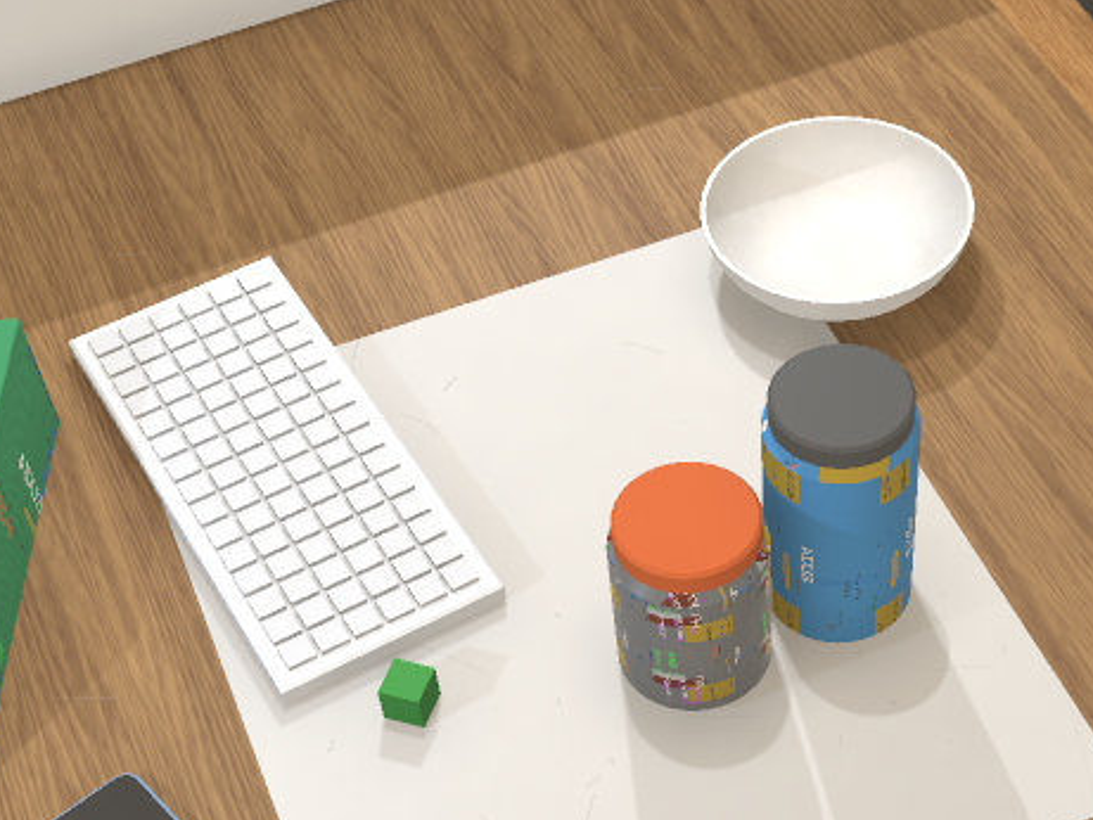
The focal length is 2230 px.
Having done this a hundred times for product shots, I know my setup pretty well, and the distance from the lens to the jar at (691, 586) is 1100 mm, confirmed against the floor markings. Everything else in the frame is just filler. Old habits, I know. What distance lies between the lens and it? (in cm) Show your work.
Distance = 110.0 cm (given)
So the depth is 110.0 cm.
